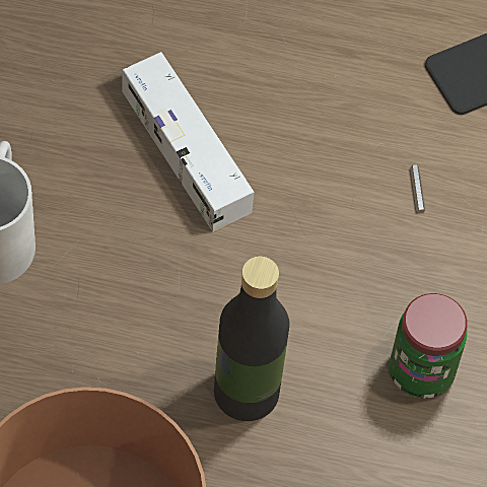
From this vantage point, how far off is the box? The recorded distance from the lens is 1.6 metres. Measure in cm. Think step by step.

Distance from the camera ~ 160.0 cm (from the question)
No estimate is needed, so the answer is 160.0 cm.
